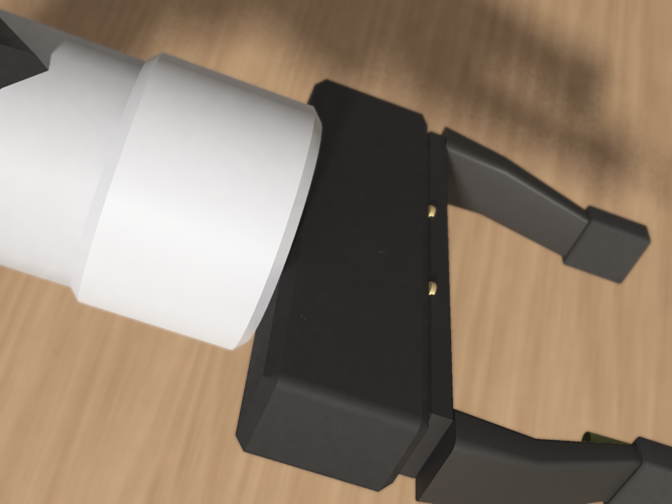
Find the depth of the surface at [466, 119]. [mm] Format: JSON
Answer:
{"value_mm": 541}
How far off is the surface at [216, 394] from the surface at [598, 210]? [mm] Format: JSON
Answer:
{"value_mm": 206}
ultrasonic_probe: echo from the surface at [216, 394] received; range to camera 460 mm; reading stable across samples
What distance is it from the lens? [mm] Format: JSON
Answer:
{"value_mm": 460}
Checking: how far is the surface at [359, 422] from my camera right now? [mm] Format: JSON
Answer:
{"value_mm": 222}
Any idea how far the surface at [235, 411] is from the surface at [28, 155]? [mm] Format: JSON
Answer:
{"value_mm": 240}
